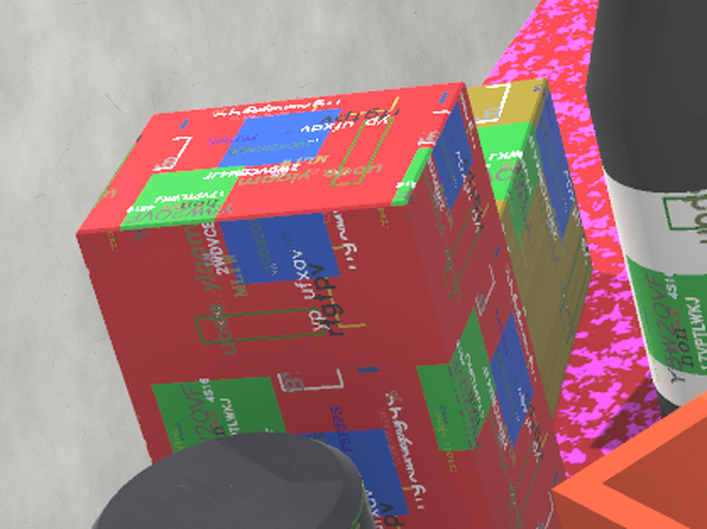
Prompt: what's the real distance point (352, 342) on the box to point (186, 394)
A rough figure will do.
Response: 2 in

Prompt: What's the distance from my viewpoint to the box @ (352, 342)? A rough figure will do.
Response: 32 in

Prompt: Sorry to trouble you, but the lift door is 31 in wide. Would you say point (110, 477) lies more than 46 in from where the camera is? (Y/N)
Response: Y

